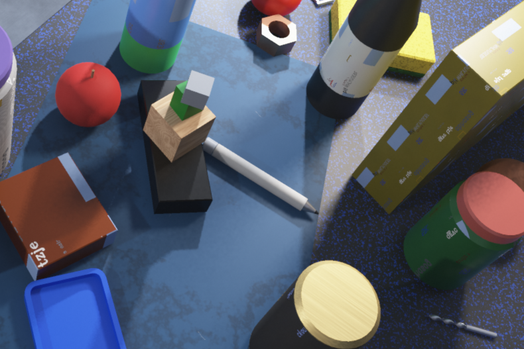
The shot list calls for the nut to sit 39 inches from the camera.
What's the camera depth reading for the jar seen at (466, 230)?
~26 inches

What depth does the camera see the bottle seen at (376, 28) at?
~28 inches

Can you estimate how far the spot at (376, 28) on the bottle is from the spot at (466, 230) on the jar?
~8 inches

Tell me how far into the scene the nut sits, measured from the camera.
~34 inches

